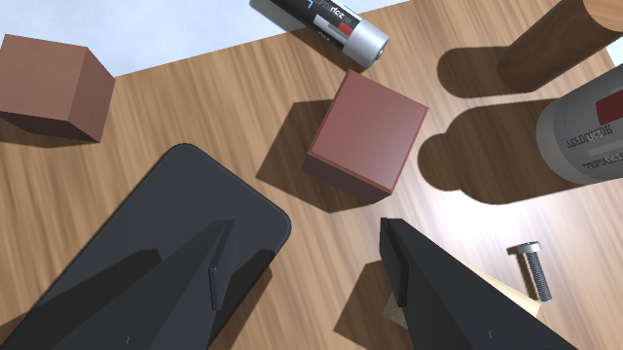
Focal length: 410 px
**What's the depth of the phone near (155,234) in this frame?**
20 cm

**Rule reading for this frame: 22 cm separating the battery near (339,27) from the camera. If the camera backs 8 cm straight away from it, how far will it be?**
30 cm

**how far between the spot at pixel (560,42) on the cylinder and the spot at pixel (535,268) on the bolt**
11.5 cm

